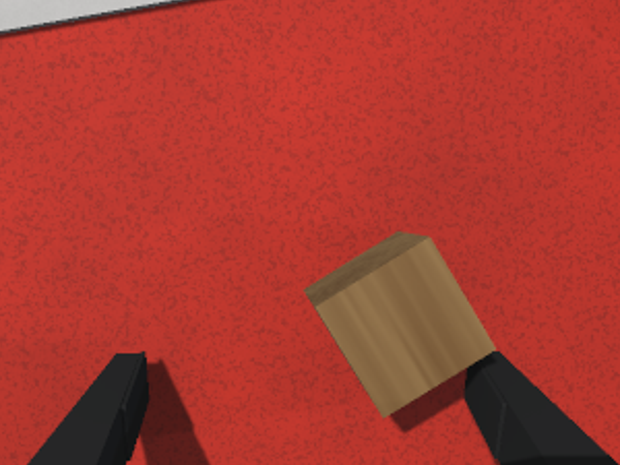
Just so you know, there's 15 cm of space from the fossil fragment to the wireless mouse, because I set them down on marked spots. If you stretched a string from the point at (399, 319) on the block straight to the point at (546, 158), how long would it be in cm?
Straight line: 7 cm.
